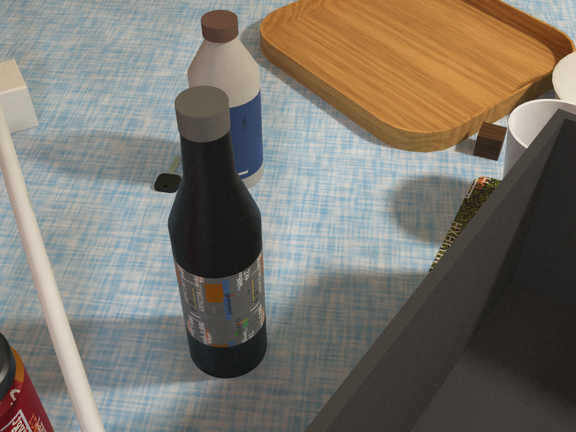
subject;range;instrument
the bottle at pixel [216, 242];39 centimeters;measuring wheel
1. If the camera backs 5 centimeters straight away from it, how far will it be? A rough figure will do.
44 centimeters.
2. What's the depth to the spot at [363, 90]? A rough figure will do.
About 70 centimeters.
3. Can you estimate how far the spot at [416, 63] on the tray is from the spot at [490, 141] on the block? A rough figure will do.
About 15 centimeters.
